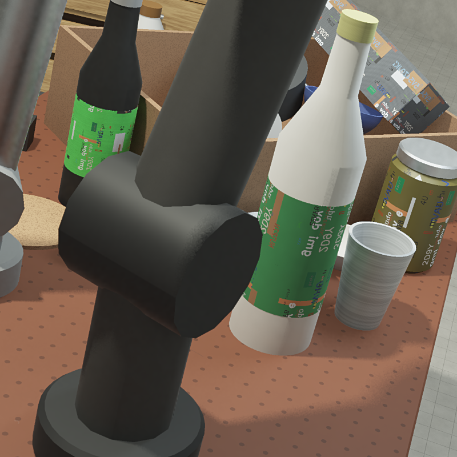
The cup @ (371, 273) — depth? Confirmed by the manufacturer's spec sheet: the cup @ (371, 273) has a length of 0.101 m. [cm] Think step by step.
Physical size = 10.1 cm (given)
Edges: (365, 330), (384, 224)
Apparent size = sqrt((384 - 365)**2 + (330 - 224)**2) = 108 px
Focal length ~ 1050 px
Depth = focal length * physical size / apparent size = 1050 * 10.1 / 108 = 98.2 cm
